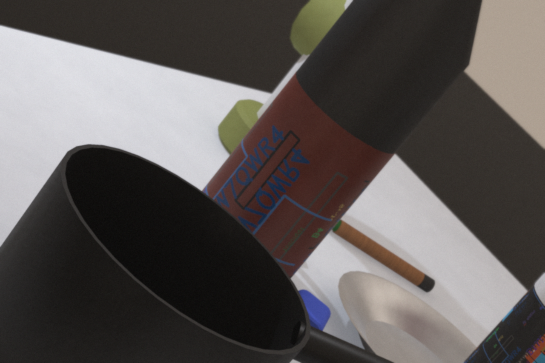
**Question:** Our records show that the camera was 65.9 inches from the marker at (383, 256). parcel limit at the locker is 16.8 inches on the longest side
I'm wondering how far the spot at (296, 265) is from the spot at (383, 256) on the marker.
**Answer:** Roughly 14.3 inches

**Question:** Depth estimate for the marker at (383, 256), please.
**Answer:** 65.9 inches

